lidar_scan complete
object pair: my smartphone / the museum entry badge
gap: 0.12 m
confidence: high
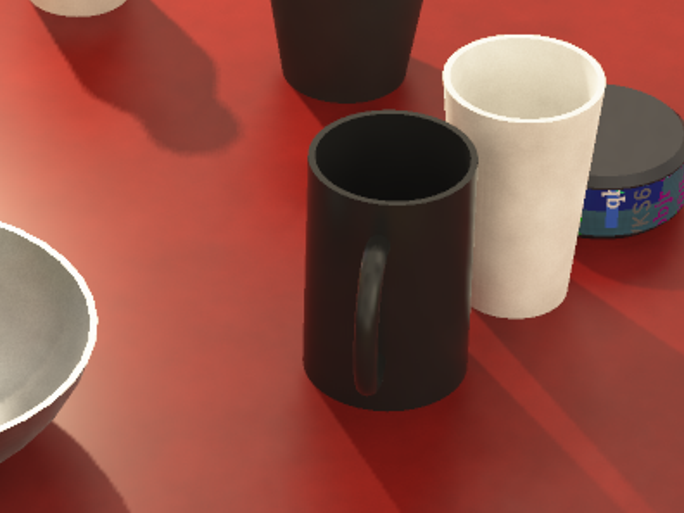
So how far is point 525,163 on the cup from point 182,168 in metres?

0.21

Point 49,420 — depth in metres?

1.79

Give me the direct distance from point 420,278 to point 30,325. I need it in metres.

0.17

